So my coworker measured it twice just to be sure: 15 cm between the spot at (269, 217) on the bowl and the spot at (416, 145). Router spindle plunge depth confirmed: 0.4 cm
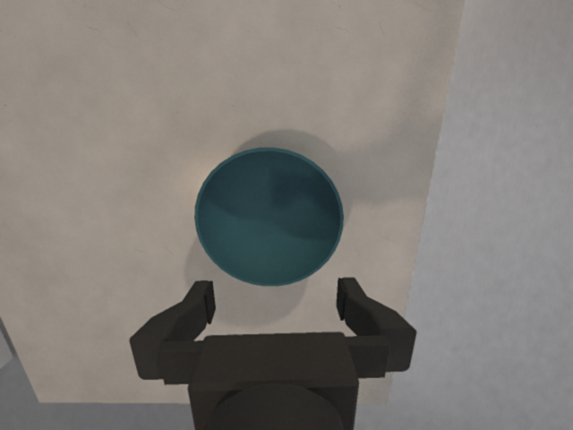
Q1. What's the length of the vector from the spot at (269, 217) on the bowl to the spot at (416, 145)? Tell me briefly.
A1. It comes to 15 cm.

